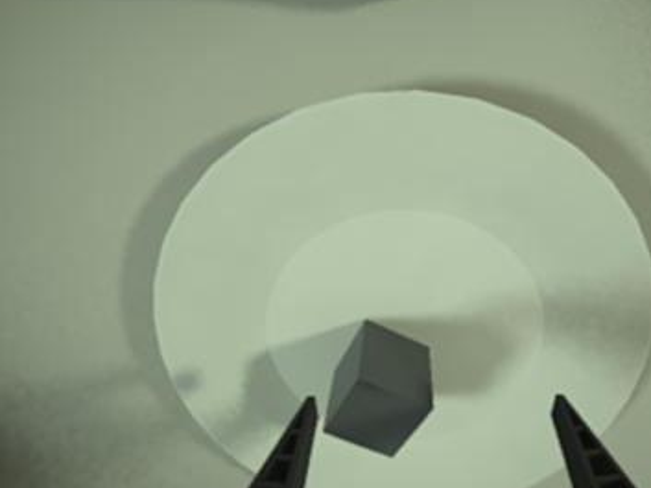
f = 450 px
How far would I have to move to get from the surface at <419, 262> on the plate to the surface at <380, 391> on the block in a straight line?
Estimated: 6 cm.
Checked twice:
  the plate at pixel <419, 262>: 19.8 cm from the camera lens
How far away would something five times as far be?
That would be 99 cm.
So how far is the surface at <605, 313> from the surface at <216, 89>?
It comes to 20.4 cm.
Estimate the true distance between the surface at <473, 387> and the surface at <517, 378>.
2.4 cm
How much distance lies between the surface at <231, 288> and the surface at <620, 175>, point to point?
I get 18.7 cm.
